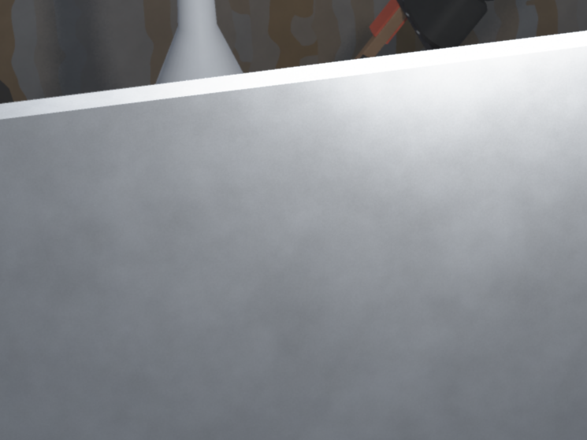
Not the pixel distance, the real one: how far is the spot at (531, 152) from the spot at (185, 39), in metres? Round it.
0.57
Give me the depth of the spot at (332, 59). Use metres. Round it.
2.16
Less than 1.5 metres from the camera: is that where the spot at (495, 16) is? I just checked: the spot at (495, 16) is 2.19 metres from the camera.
no
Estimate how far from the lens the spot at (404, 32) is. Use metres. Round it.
2.17
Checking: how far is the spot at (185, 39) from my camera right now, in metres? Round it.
1.58
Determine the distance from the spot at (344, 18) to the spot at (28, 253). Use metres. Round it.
1.17
